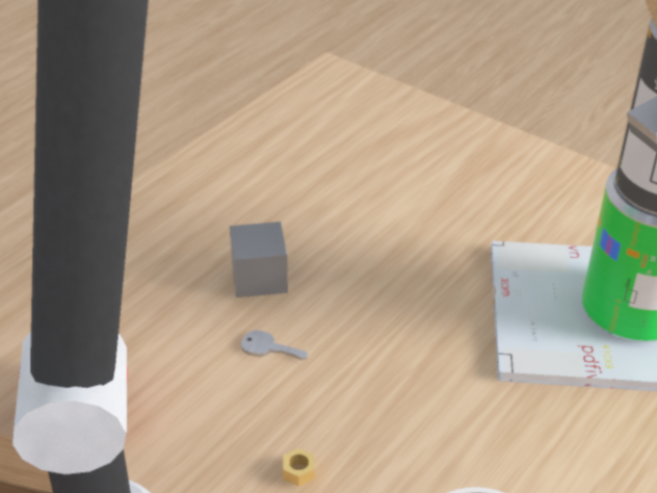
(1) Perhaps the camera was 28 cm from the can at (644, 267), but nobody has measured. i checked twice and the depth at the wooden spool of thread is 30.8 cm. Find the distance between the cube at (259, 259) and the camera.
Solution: About 79.4 cm
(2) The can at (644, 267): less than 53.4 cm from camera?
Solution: No
